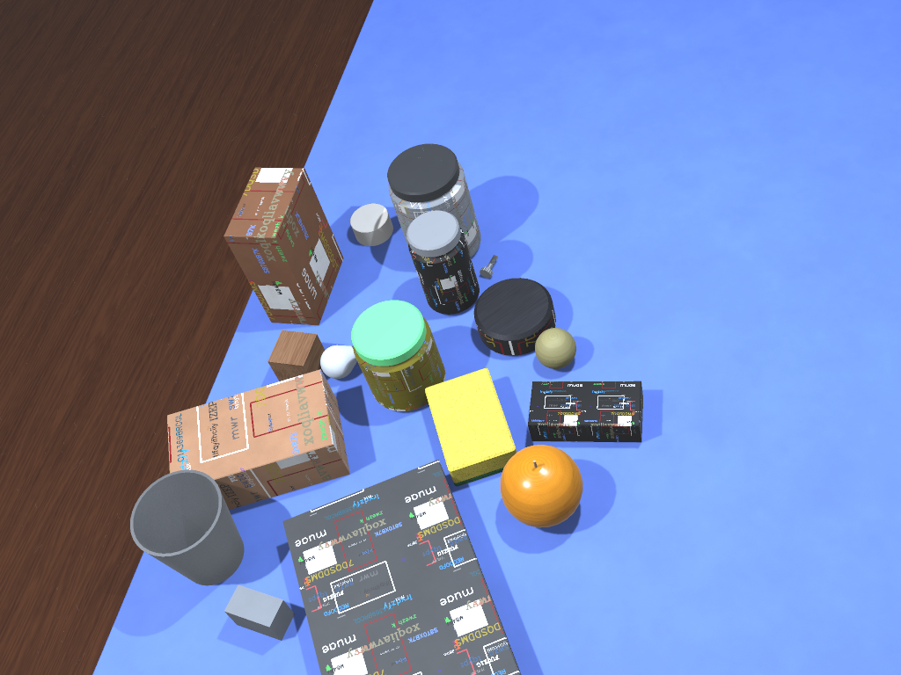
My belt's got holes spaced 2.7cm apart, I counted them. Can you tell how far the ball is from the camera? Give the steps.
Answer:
Physical size ≈ 4.1 cm
Endpoints: (535, 348), (575, 348)
Size in pixels = 575 - 535 = 40 px
Focal length ≈ 1060 px
Distance = focal length * physical size / size in pixels = 1060 * 4.1 / 40 = 108.7 cm
